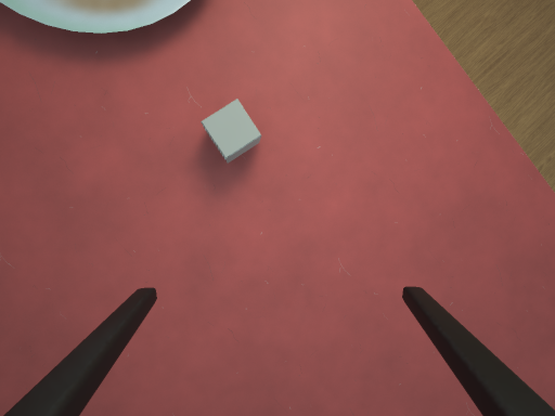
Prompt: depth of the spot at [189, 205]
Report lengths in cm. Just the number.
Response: 27

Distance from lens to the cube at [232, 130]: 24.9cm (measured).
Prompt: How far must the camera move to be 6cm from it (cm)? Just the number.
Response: 18.9

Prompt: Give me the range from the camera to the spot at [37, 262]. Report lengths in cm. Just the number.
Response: 26.9

